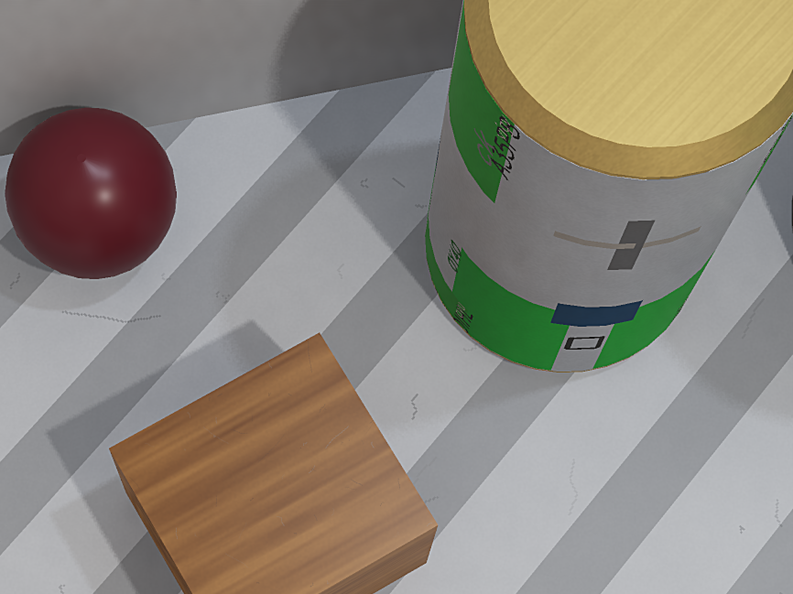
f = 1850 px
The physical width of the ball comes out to 3.8 centimeters.
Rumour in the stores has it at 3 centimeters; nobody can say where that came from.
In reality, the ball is 3.8 centimeters wide.
